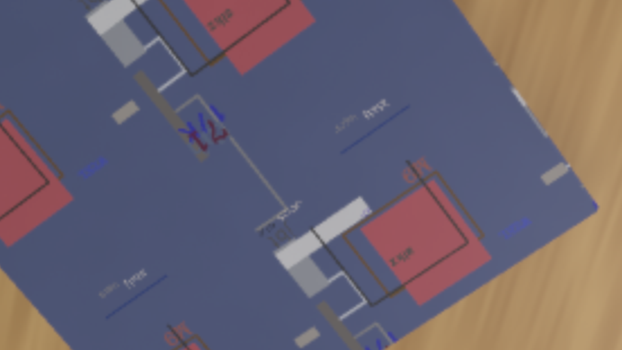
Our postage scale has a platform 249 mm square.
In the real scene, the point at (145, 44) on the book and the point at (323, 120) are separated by 49 mm, point to point.
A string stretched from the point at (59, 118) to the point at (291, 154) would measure 60 mm.
